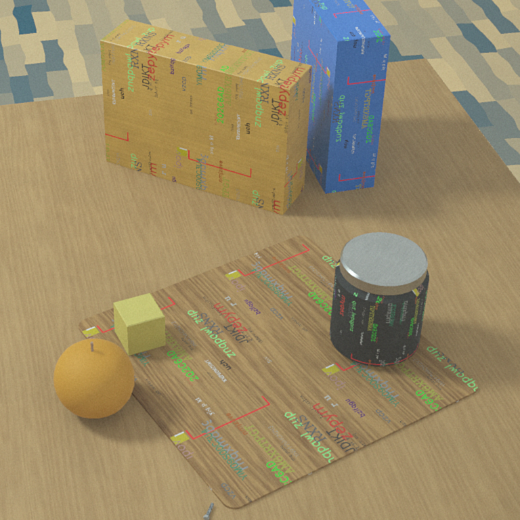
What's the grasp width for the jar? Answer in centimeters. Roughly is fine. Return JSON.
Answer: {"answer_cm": 9}
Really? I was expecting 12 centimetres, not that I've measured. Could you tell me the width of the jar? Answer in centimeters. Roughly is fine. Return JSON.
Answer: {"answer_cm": 9}
